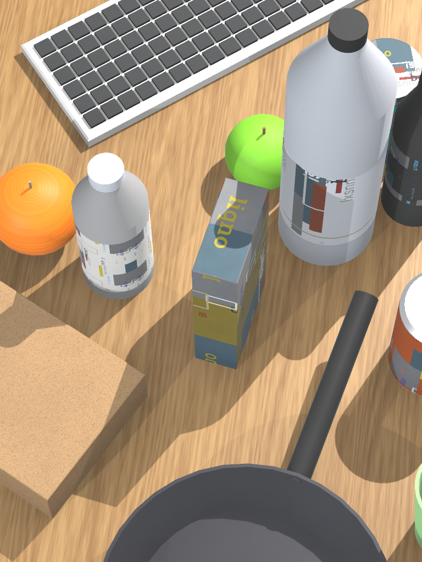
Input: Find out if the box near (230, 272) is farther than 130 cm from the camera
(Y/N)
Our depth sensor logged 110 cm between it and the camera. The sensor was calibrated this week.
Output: N
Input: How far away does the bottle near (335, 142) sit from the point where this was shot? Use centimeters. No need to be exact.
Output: 110
